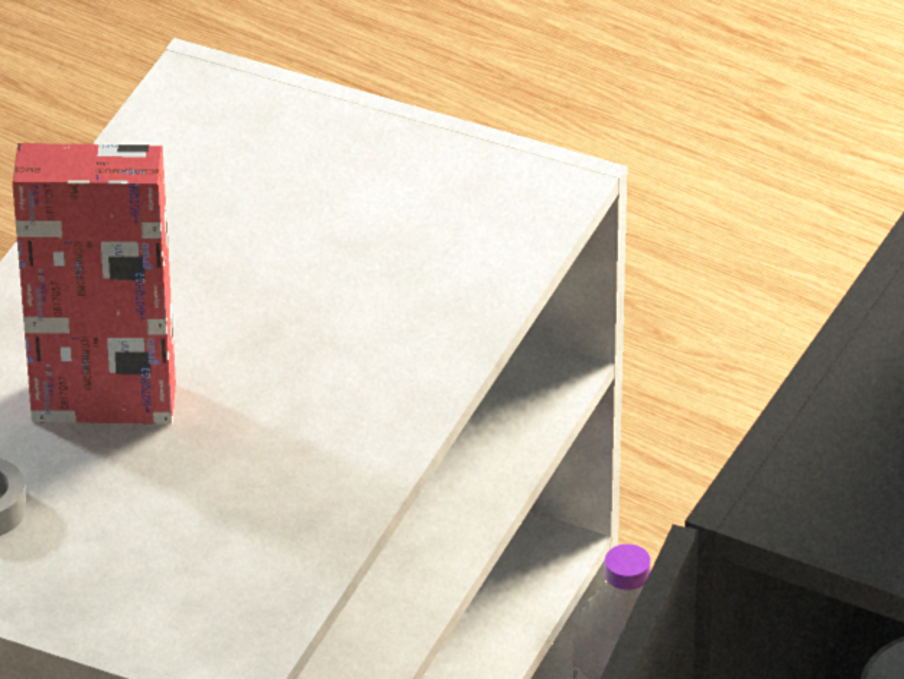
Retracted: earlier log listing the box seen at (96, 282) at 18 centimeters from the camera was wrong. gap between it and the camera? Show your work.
Physical size ≈ 8.7 cm
Edges: (20, 287), (169, 279)
Size in pixels = √((169 − 20)² + (287 − 279)²) = 149 px
Focal length ≈ 5260 px
Depth = focal length × physical size ÷ size in pixels = 5260 × 8.7 ÷ 149 = 307.1 cm
